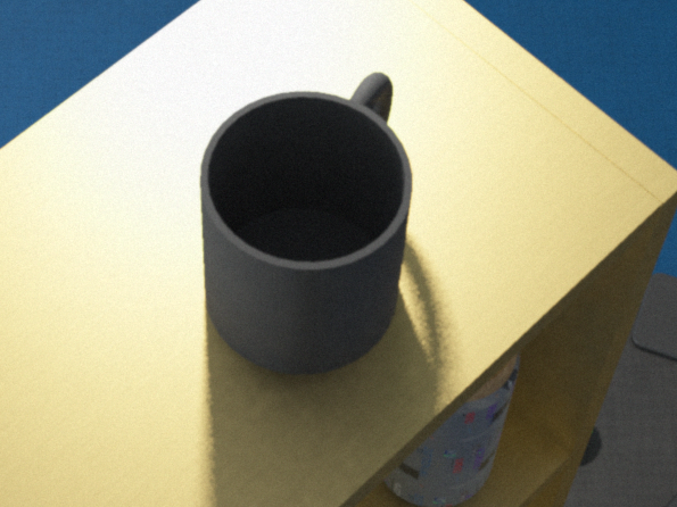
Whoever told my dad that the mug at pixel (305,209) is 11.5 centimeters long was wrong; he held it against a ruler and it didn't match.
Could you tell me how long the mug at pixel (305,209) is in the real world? 11.3 centimeters.
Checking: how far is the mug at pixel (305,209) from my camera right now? 77.5 centimeters.
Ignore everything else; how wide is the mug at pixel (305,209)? 7.6 centimeters.
